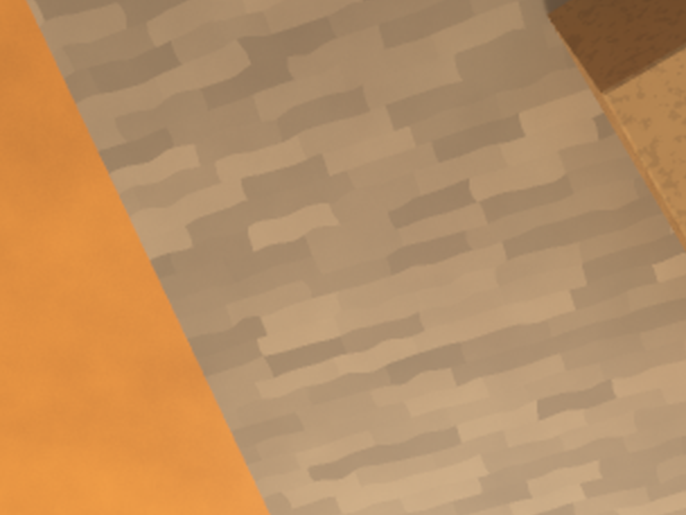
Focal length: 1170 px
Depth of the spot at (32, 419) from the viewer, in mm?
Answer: 412 millimetres or so.
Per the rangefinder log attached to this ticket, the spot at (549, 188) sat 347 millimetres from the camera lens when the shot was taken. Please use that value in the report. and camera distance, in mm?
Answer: You said it's 347 millimetres.
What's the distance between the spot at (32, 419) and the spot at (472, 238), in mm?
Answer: It comes to 153 millimetres.
